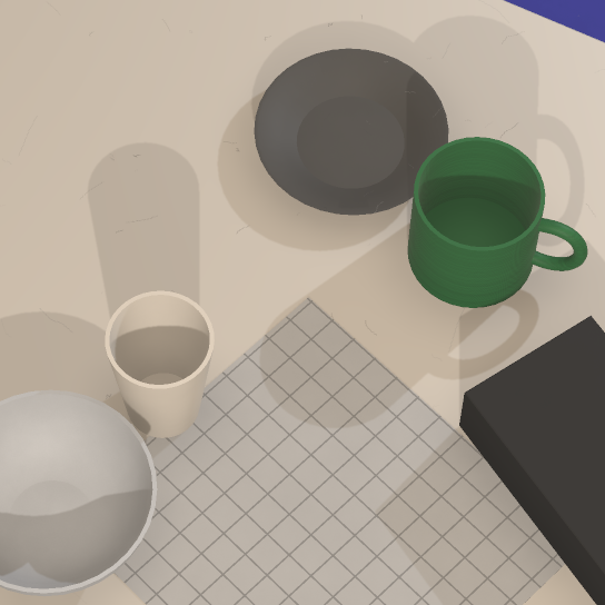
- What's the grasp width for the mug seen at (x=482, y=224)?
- 0.11 m.
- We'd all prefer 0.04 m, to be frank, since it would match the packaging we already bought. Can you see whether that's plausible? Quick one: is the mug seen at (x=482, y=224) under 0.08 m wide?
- No.
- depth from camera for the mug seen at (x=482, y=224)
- 2.03 m.
